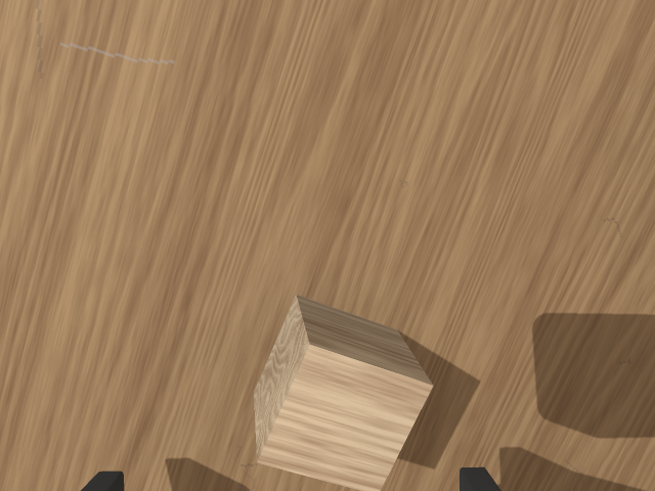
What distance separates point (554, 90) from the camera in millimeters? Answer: 140
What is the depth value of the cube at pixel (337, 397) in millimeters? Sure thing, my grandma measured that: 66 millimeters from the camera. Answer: 66
